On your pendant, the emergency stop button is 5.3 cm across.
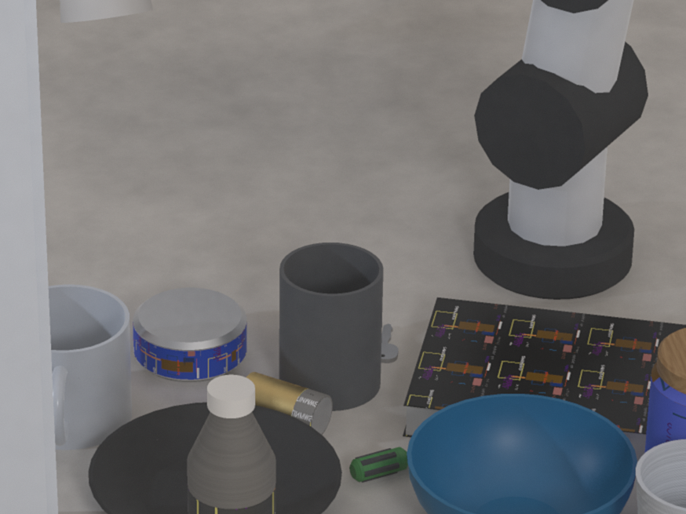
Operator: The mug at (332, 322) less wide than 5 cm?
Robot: no
